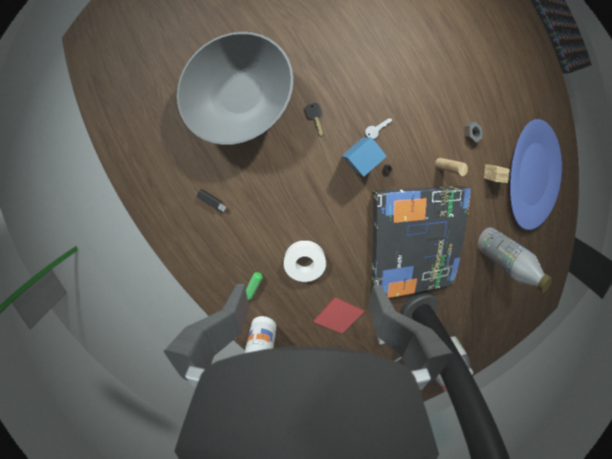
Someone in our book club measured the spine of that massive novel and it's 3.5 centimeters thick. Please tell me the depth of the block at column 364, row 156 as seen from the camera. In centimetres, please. 28
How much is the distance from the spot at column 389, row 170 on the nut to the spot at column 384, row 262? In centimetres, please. 15.5
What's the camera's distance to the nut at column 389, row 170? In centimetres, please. 32.9
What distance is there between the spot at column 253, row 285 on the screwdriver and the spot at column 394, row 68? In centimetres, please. 44.1
